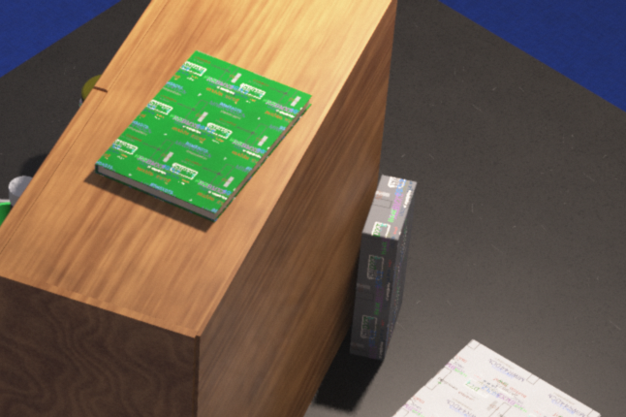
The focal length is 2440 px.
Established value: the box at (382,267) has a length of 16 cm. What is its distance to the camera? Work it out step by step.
Physical span = 16.0 cm (as stated)
Opposite edges: (370, 357), (393, 178)
Span in the image = sqrt((393 - 370)^2 + (357 - 178)^2) = 180 px
Depth = focal length * physical span / span in the image = 2440 * 16.0 / 180 = 216.9 cm
